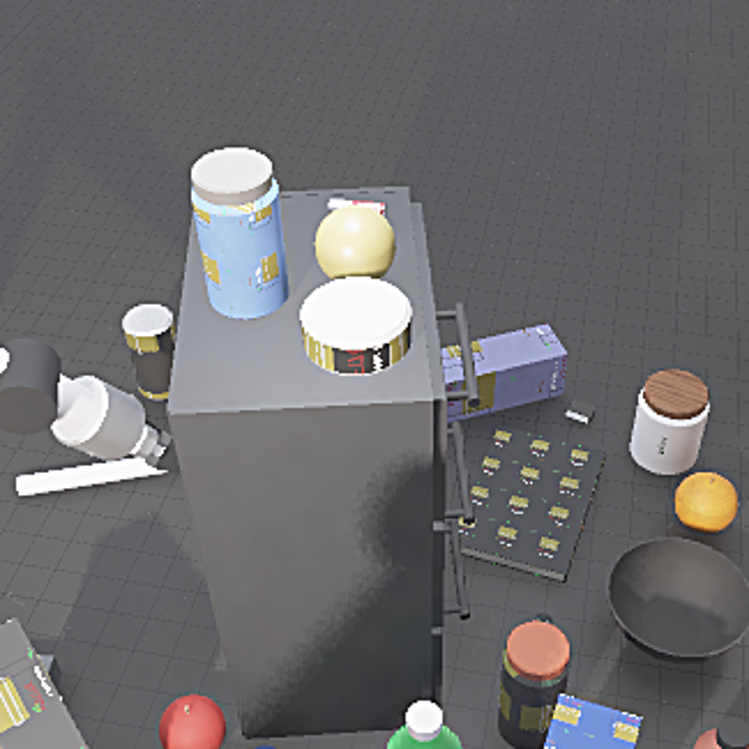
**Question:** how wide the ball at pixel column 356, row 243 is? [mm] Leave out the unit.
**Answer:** 63

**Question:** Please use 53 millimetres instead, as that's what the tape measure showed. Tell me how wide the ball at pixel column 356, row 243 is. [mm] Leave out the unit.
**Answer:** 53

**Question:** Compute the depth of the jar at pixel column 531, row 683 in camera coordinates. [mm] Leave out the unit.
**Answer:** 879

